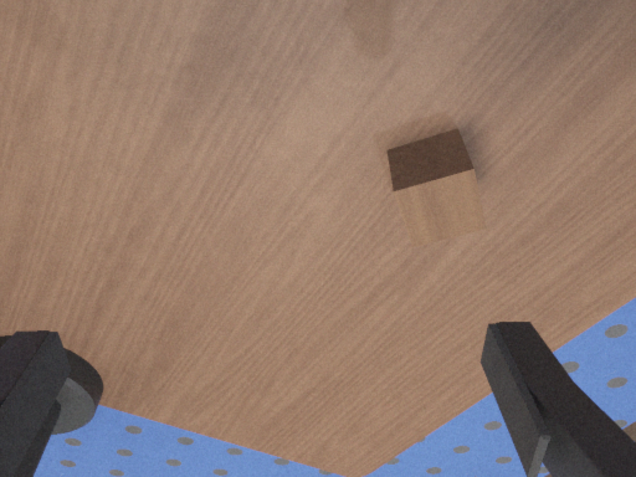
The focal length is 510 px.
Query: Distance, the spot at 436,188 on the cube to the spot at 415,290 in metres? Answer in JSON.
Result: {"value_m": 0.098}
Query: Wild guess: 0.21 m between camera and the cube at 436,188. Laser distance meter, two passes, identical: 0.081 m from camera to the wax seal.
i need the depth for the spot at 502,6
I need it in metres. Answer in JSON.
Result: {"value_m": 0.188}
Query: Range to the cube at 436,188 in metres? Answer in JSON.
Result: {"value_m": 0.203}
